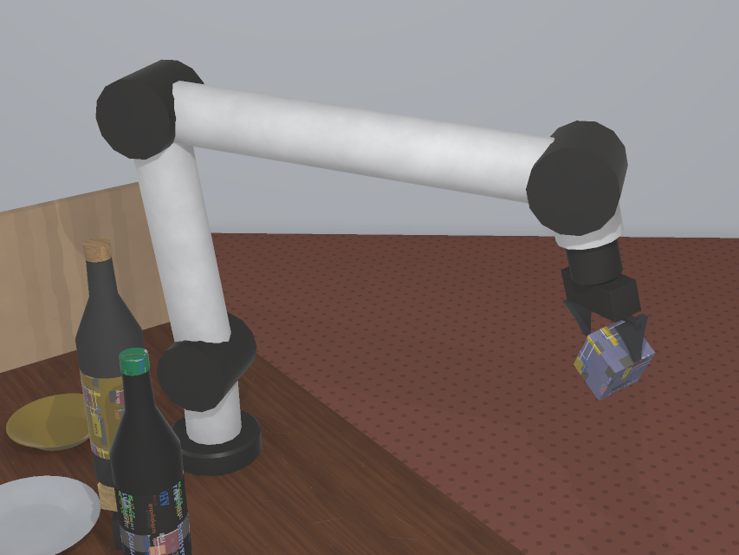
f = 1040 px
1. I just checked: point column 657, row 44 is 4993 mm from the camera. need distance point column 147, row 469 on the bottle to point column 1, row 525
Straight line: 455 mm.
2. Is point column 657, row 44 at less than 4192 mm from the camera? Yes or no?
No.
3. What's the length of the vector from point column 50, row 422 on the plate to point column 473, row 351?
I get 2423 mm.
